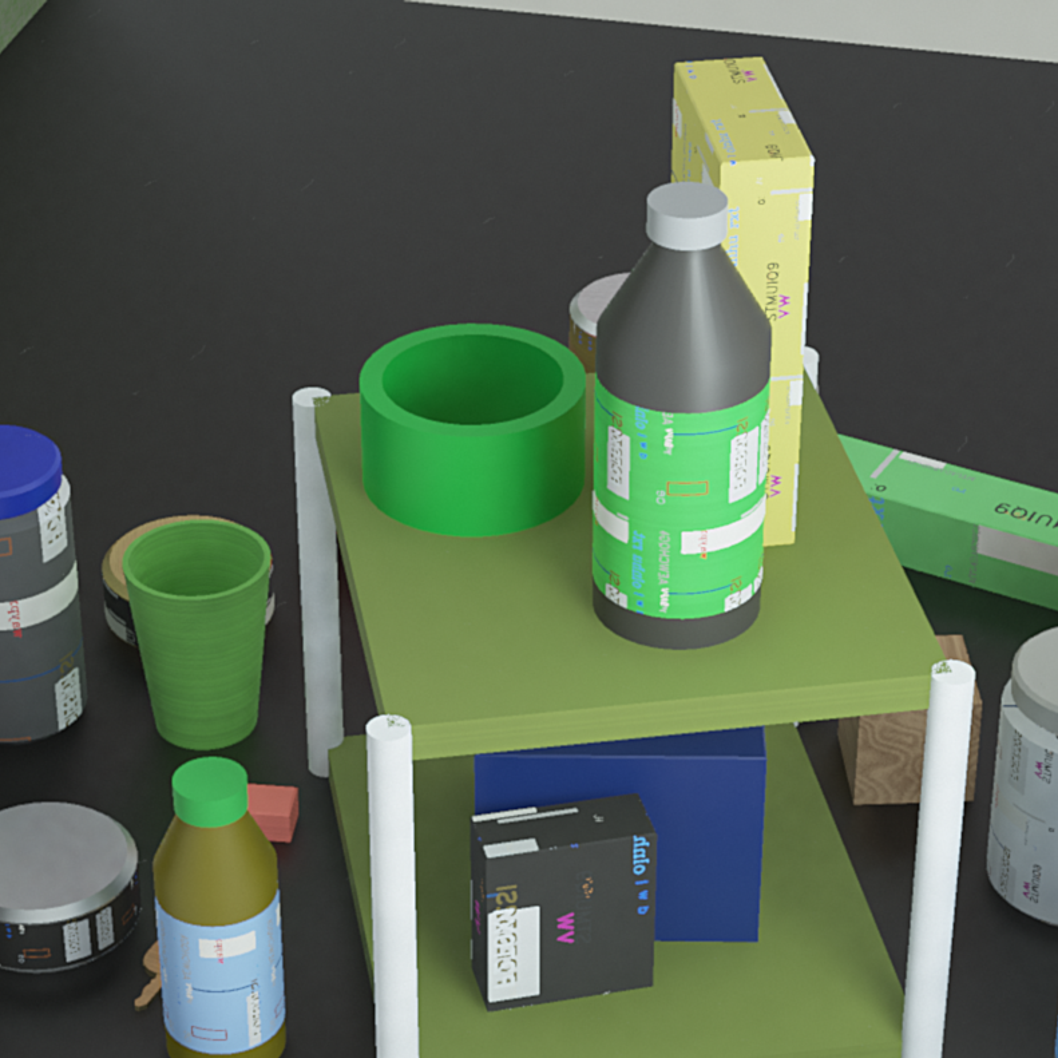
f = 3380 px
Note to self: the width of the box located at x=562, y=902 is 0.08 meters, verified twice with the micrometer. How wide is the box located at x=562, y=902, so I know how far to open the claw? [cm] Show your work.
True span ≈ 8.0 cm (your figure)
There's nothing to calculate: the width is 8.0 cm.
